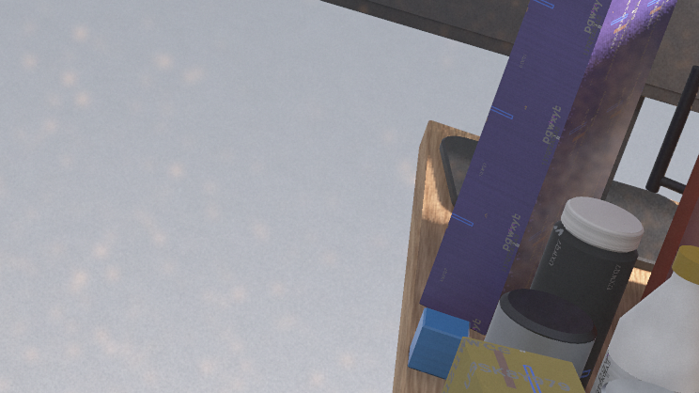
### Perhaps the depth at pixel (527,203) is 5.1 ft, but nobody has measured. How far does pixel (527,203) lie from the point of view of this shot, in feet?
6.4 ft from the camera.

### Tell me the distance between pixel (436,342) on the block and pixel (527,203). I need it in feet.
About 0.4 ft.

